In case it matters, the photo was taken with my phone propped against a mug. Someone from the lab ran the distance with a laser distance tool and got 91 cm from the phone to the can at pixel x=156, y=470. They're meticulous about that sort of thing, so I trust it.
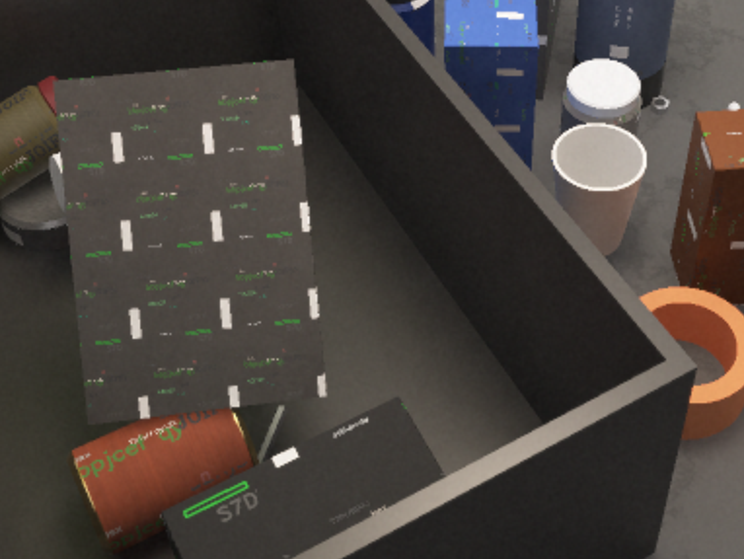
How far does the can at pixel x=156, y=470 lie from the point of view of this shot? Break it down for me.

Depth ≈ 91.0 cm (given)
Answer: 91.0 cm
